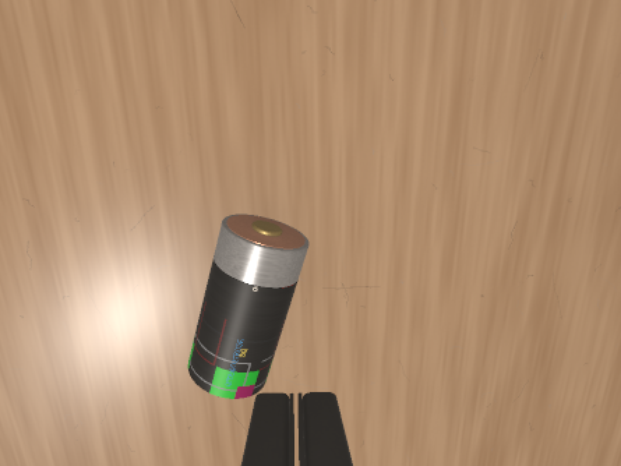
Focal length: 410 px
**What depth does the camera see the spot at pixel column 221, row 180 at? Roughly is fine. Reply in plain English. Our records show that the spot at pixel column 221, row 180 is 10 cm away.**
10 cm.

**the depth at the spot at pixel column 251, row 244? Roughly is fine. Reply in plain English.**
8 cm.

